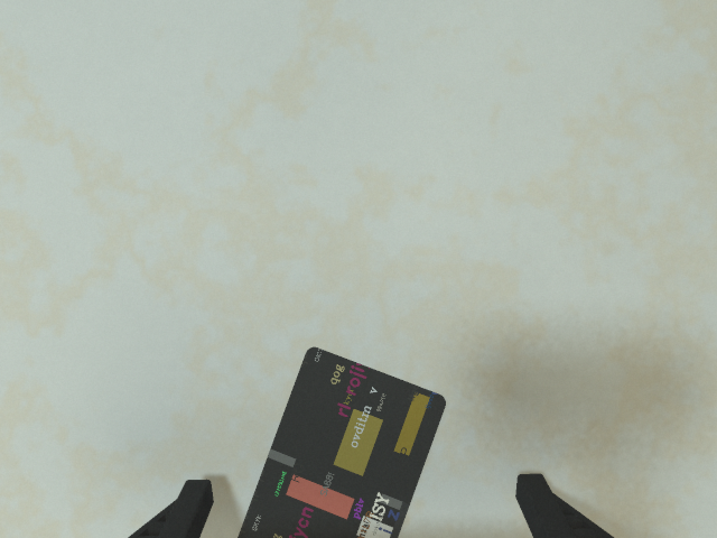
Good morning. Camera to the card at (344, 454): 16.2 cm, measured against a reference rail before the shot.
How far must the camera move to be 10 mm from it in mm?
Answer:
152 mm.
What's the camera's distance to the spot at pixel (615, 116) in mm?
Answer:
162 mm.
